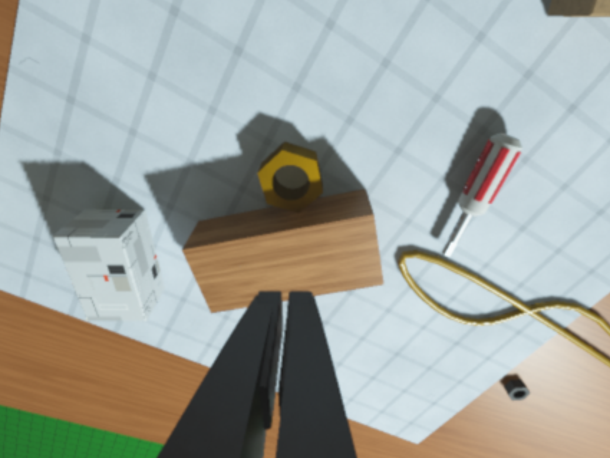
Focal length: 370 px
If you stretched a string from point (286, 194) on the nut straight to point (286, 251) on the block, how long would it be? Roughly 3.4 cm in a straight line.
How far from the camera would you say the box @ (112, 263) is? 20.6 cm.
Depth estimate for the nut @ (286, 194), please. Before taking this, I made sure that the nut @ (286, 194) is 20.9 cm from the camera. It's 20.9 cm.
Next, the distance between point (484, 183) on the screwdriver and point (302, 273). It comes to 11.1 cm.
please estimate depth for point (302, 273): The camera is 20.6 cm from point (302, 273).
